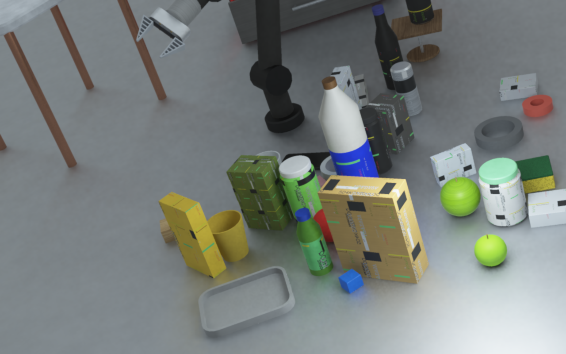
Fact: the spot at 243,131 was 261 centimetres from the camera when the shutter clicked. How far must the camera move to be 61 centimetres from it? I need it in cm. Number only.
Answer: 200
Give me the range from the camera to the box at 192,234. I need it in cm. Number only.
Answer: 201
